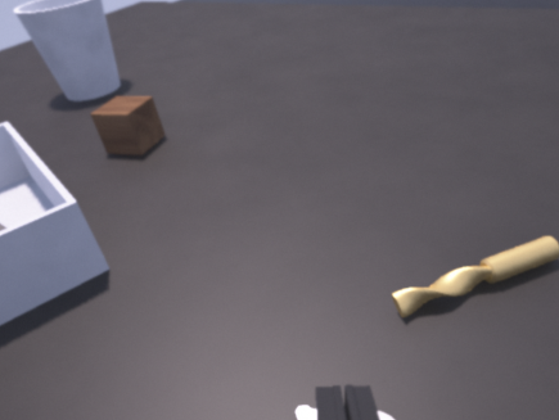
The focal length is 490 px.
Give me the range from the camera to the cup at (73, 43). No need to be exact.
50 cm.
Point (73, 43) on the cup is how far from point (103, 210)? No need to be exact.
24 cm.
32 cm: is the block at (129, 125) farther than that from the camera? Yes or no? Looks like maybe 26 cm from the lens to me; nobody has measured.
Yes.
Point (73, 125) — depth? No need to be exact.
49 cm.
